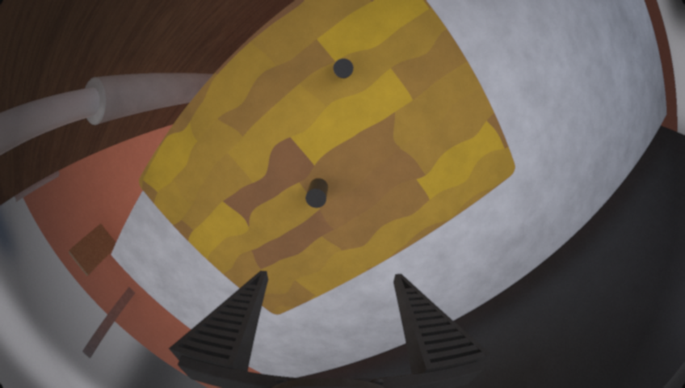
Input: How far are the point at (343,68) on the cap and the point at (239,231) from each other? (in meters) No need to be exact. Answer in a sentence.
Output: The 3D distance between the point at (343,68) on the cap and the point at (239,231) comes to 0.29 m.
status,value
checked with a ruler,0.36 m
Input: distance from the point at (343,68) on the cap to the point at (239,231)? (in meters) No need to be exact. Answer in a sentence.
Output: Measured point to point, the point at (343,68) on the cap and the point at (239,231) are 0.36 m apart.
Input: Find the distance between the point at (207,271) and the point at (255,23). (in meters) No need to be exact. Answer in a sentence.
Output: The straight-line distance between the point at (207,271) and the point at (255,23) is 1.03 m.
